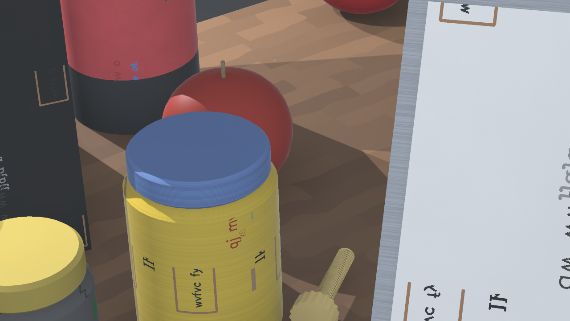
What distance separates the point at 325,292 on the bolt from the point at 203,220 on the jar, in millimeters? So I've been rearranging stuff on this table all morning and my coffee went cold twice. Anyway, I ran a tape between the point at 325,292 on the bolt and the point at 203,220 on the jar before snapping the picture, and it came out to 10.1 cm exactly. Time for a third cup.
101 millimeters, as you mentioned.
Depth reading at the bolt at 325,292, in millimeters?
That's 703 millimeters.
